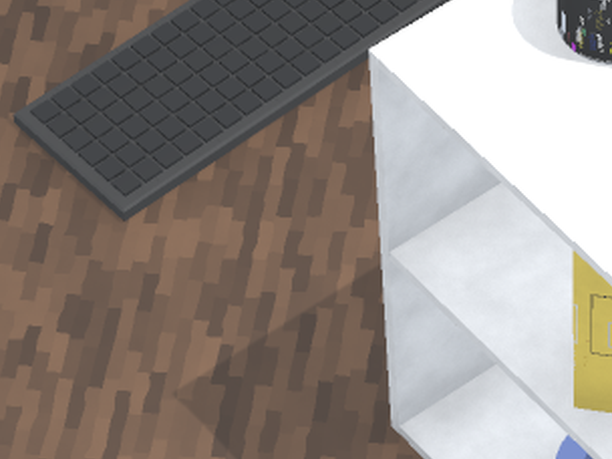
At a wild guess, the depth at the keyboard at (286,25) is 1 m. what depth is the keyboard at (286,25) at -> Around 3.05 m
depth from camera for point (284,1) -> Around 3.07 m
